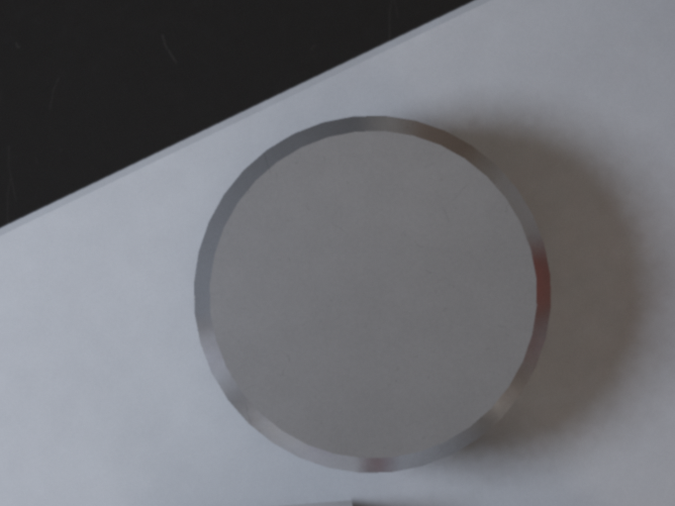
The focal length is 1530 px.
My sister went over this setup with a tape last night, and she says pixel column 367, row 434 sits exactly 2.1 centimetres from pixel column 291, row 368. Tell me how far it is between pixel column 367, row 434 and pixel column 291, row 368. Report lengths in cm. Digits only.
2.1
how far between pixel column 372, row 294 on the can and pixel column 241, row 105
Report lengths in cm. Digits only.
86.3
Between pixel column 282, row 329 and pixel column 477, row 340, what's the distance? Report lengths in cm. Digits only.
4.1
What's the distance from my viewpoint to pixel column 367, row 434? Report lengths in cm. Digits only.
31.8
